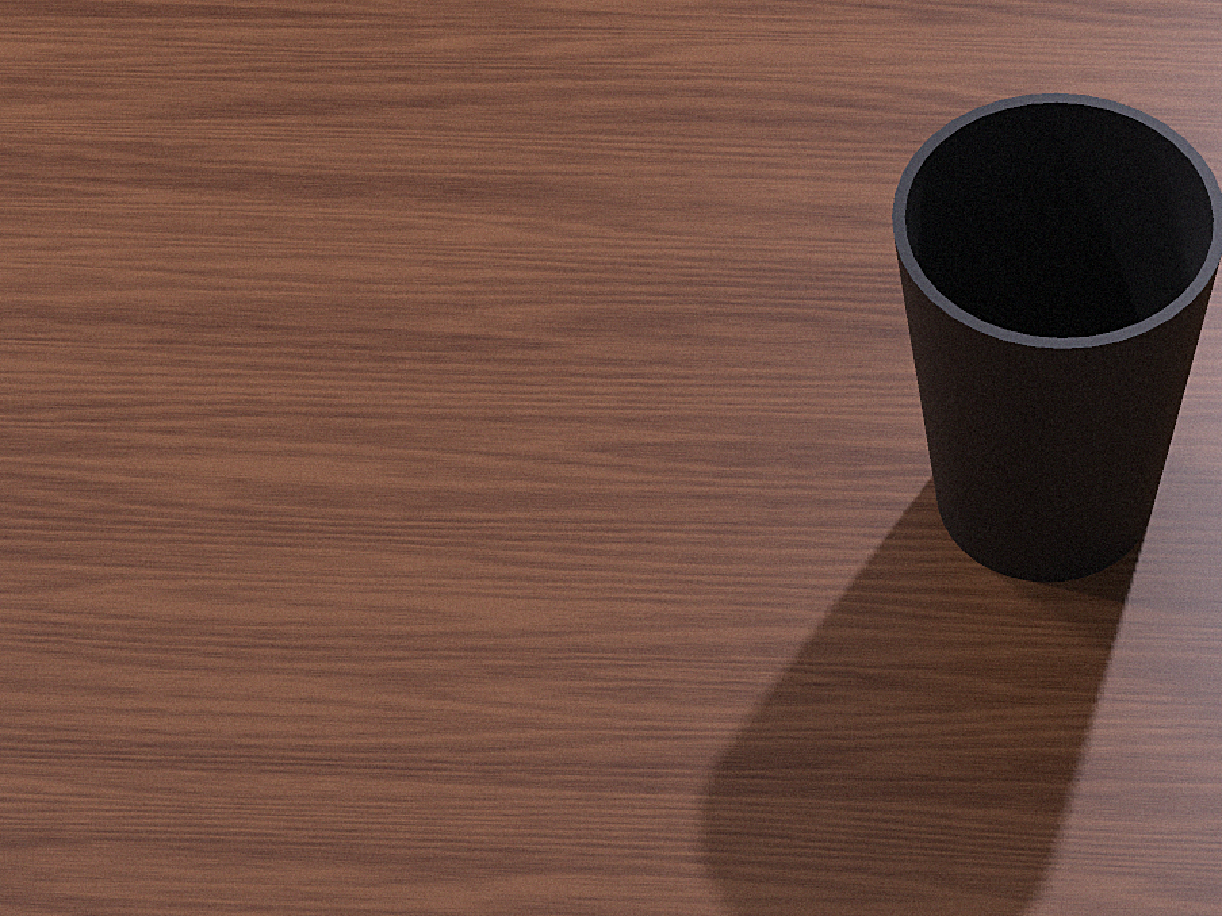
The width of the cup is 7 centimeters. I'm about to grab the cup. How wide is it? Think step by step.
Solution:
True size = 7.0 cm (from the question)
No estimate is needed, so the answer is 7.0 cm.
